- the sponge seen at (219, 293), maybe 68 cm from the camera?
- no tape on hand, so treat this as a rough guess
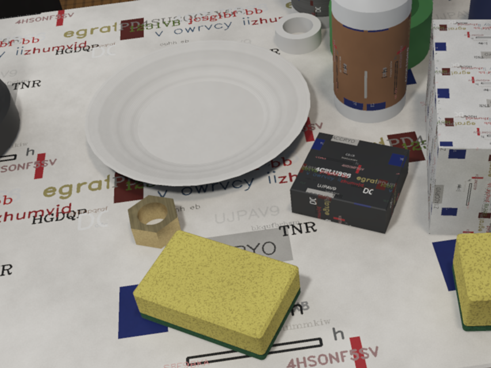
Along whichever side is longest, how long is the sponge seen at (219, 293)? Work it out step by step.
Depth ≈ 55.7 cm
Endpoints: (151, 267), (287, 316)
Size in pixels = √((287 − 151)² + (316 − 267)²) = 145 px
Focal length ≈ 750 px
True size = depth × size in pixels ÷ focal length = 55.7 × 145 ÷ 750 = 10.8 cm
